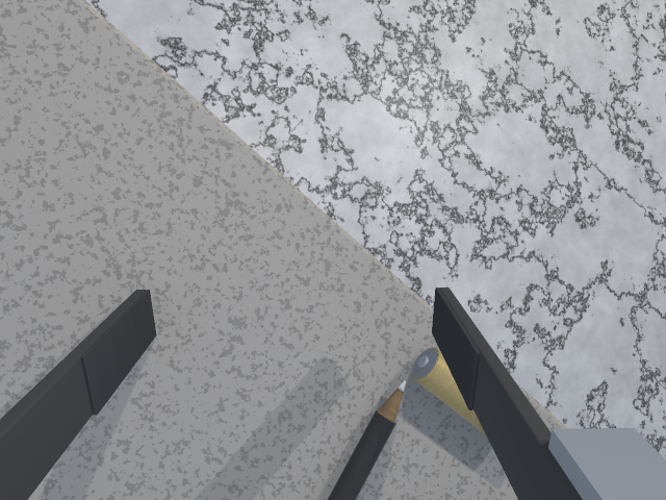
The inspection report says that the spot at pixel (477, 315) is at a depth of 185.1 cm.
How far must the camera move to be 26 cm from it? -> 159.1 cm.
